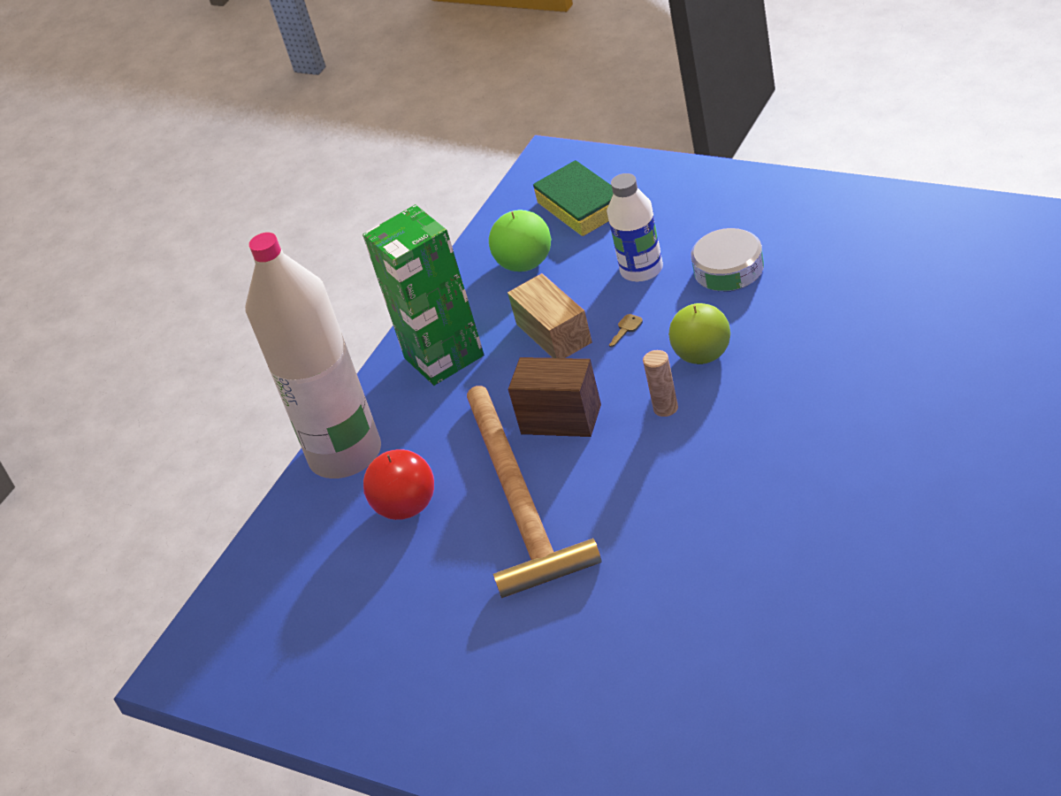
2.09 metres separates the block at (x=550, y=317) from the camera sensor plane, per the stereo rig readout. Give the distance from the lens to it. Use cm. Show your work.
Depth = 209.0 cm (as stated)
There's nothing to calculate: the depth is 209.0 cm.
